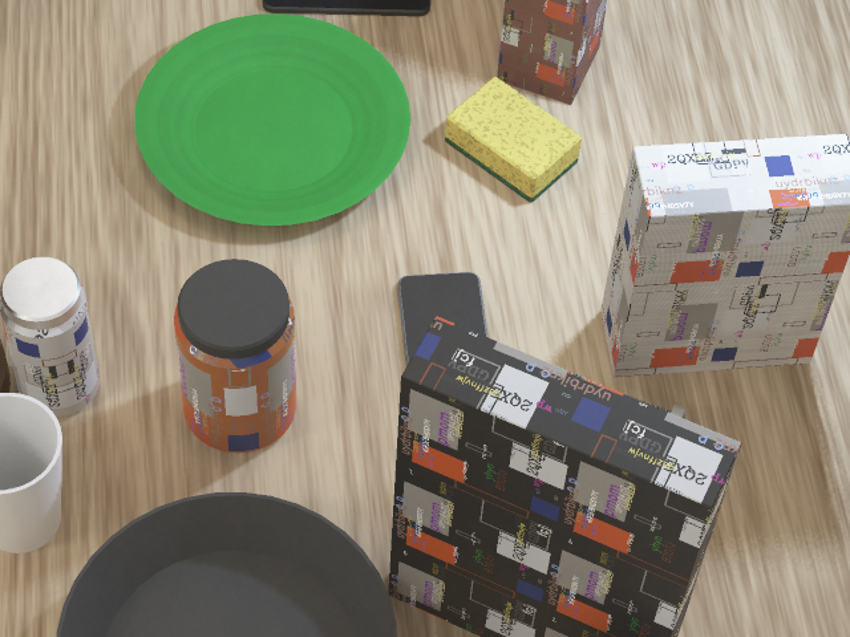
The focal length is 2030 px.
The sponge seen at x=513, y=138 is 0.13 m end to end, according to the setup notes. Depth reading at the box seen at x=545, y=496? 1.59 m.
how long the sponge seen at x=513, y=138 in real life 0.13 m.
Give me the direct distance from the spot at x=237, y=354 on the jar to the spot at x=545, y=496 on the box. 0.35 m.
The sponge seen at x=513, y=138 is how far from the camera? 2.11 m.
